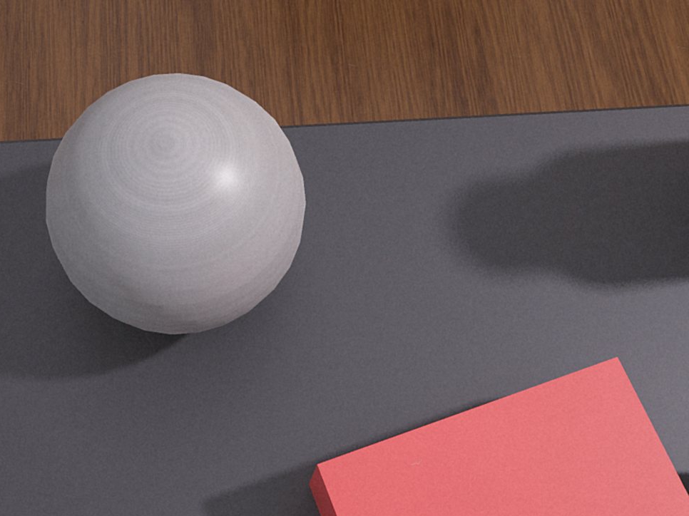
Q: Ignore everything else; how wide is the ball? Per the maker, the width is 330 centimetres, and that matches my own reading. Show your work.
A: 330 centimetres can't be right, so I'll go by the picture.
Depth ~ 23.5 cm
Endpoints: (47, 185), (302, 221)
Apparent span = sqrt((302 - 47)**2 + (221 - 185)**2) = 258 px
Focal length ~ 960 px
Actual span = depth * apparent span / focal length = 23.5 * 258 / 960 = 6.3 cm
